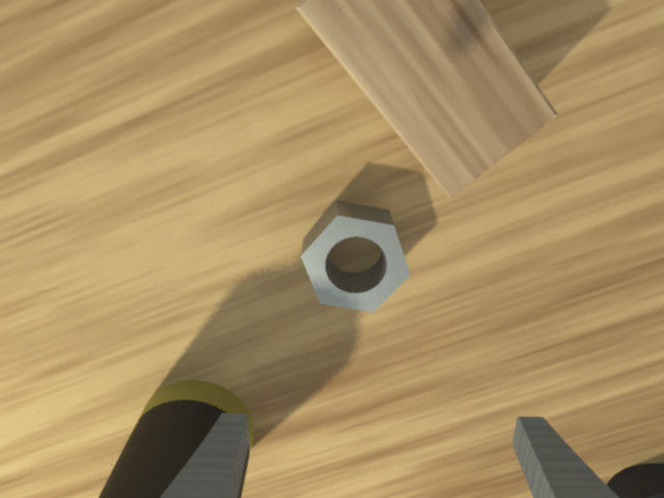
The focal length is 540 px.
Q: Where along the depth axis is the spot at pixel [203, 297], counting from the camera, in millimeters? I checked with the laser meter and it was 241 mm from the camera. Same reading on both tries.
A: 241 mm
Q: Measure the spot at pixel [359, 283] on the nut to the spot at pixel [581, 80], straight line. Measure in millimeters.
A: around 117 mm
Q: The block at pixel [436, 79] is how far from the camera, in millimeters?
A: around 170 mm
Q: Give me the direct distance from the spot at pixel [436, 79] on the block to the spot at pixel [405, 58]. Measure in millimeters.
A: around 12 mm
